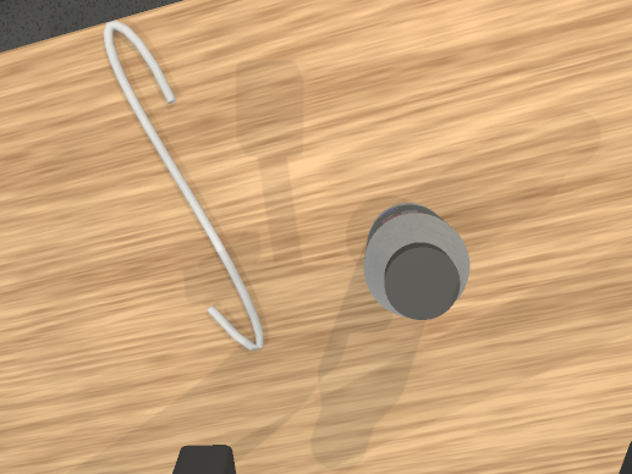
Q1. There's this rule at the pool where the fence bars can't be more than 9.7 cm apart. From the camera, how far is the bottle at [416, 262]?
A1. 19.5 cm

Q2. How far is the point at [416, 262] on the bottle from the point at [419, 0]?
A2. 16.7 cm

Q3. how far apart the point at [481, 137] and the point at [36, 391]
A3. 33.7 cm

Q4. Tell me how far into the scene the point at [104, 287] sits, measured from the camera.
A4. 33 cm

